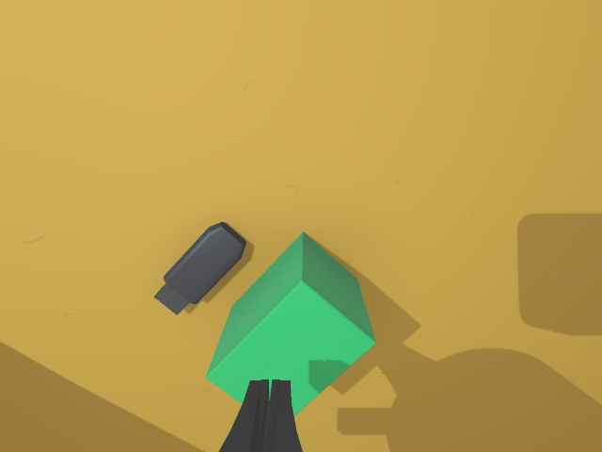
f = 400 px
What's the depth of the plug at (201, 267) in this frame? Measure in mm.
181
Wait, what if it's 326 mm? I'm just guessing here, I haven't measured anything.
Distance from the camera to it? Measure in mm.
181
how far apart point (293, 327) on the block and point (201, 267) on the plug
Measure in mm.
63
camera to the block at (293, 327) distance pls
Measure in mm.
138
